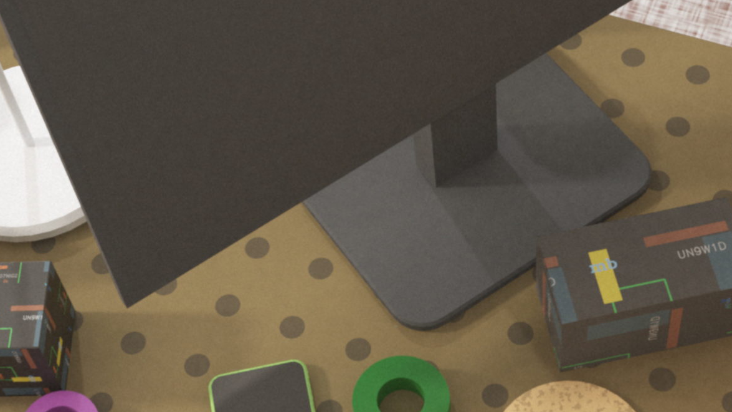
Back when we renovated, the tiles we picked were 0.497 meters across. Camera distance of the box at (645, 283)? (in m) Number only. 1.05
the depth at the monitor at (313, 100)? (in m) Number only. 0.987
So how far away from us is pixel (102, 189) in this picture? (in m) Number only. 0.926
